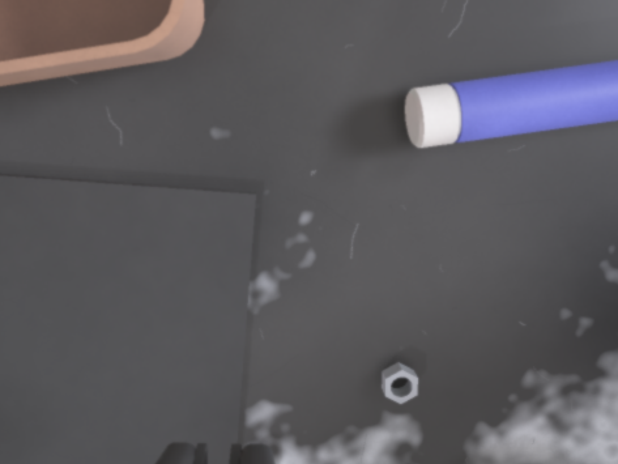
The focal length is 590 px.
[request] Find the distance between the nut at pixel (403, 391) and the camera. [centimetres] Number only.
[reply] 18.2
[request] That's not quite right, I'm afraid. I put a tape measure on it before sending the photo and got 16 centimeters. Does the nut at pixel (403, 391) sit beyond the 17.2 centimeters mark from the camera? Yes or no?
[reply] No
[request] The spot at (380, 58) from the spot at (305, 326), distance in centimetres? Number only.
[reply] 7
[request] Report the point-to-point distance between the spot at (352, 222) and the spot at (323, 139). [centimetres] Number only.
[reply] 2.2
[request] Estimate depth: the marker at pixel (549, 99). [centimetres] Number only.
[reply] 13.2
